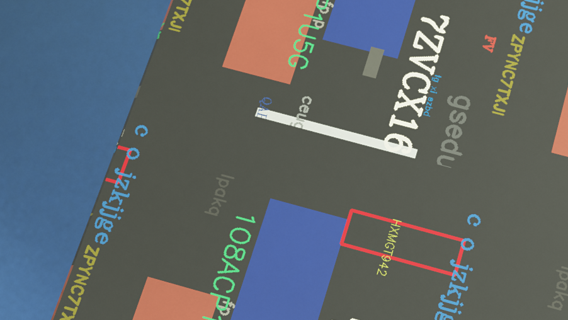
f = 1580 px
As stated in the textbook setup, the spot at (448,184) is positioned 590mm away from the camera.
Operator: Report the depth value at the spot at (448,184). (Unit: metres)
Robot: 0.59
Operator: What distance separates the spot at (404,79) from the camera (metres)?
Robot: 0.608
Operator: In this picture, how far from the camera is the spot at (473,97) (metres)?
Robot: 0.605
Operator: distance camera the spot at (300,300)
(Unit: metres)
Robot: 0.572
